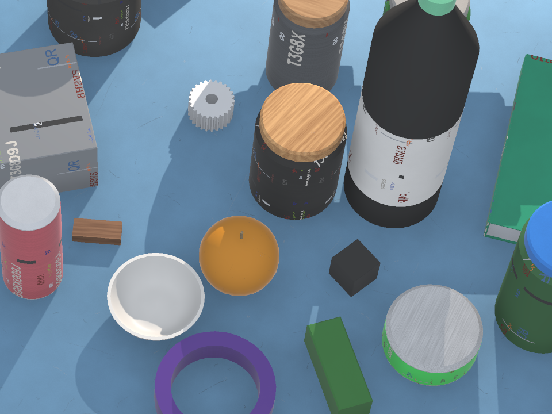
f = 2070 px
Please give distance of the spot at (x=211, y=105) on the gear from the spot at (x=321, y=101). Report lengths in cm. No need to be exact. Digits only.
14
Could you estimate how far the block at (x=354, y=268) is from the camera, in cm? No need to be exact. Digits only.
181
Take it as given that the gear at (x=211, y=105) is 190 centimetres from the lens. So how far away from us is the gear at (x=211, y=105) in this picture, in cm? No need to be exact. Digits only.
190
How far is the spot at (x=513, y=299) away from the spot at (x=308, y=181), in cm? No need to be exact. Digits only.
21
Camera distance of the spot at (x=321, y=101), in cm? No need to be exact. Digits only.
180
